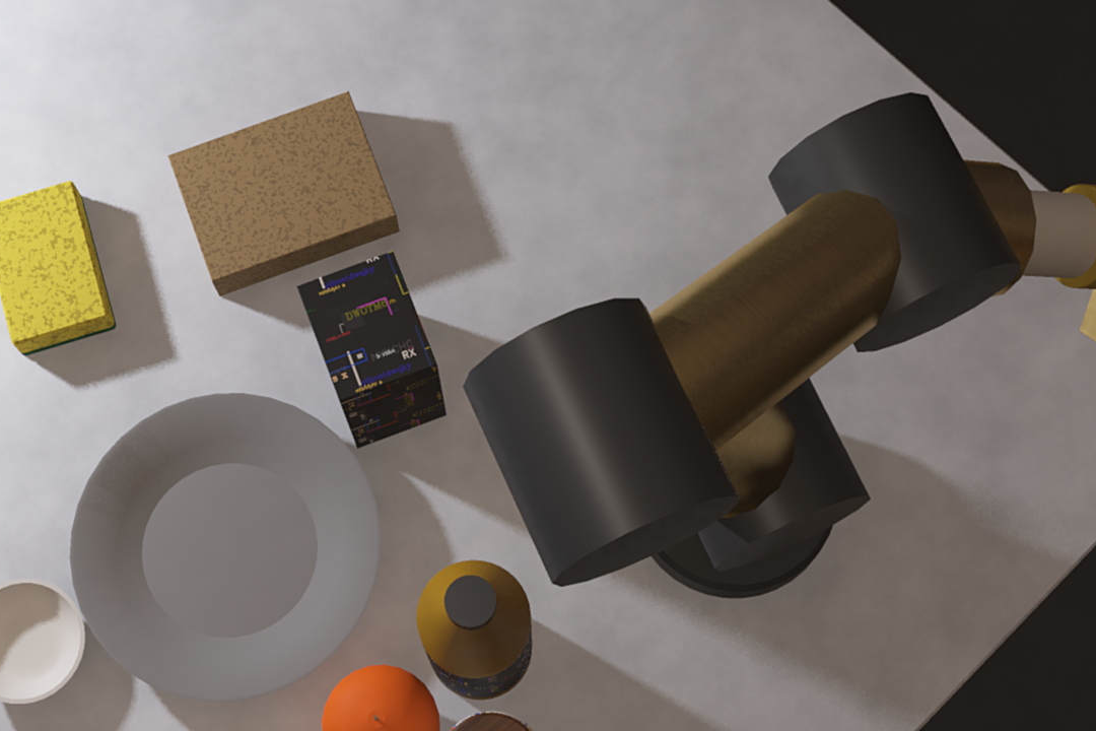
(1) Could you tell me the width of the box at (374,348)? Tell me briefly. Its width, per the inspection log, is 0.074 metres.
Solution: The width across the box at (374,348) works out to 0.074 metres.
